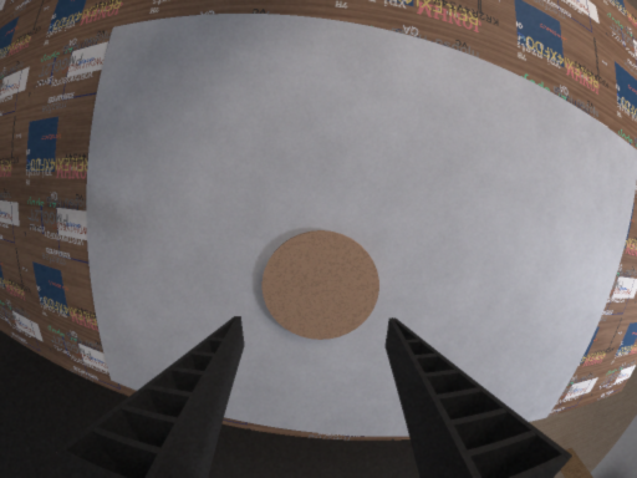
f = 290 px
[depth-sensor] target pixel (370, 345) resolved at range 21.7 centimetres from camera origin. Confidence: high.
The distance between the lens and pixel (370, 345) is 21.7 centimetres.
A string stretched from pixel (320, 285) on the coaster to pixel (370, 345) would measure 6.7 centimetres.
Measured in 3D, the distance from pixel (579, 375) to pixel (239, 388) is 40.6 centimetres.
